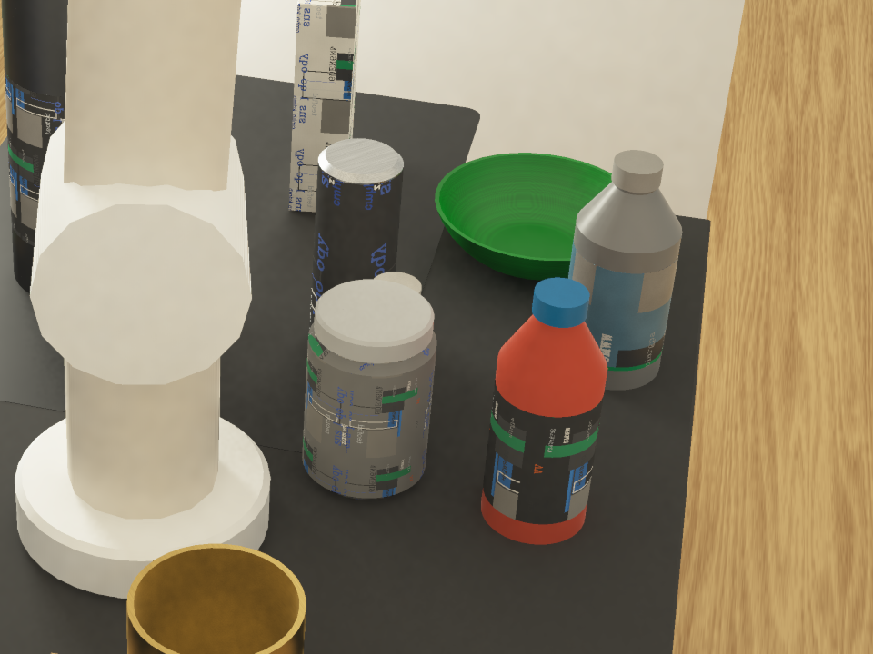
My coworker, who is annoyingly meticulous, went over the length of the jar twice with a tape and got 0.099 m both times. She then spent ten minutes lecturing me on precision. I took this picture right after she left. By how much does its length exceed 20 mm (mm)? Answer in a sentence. That comes to 79 mm.
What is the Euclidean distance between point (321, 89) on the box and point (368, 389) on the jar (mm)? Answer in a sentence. I get 256 mm.
